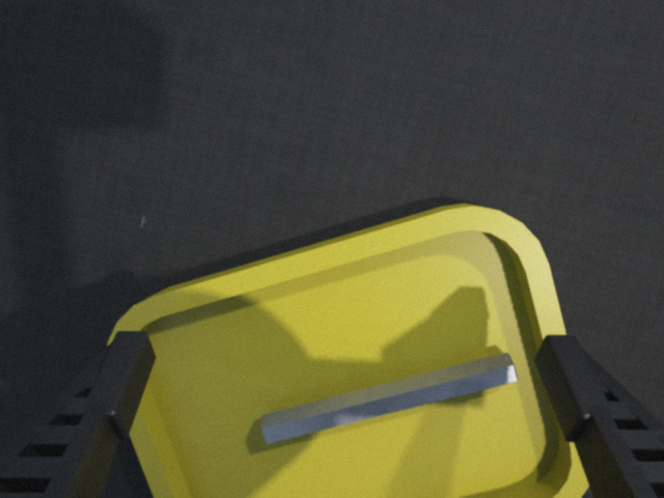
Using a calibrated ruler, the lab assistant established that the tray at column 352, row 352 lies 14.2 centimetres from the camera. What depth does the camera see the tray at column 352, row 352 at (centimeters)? That's 14.2 centimetres.
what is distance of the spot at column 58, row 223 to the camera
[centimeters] It's 14.5 centimetres away.
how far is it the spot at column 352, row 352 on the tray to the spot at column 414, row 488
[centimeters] 4.8 centimetres
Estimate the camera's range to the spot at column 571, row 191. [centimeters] 13.5 centimetres from the camera.
